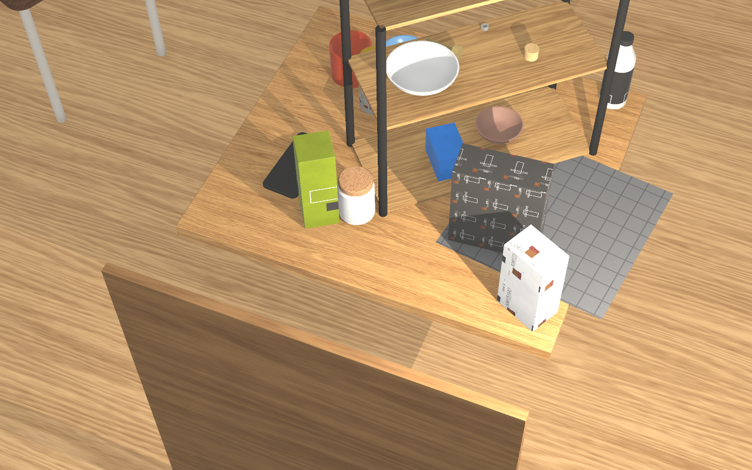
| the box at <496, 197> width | 17cm |
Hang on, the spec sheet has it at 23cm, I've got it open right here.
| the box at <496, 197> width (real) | 23cm |
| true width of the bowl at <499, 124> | 13cm |
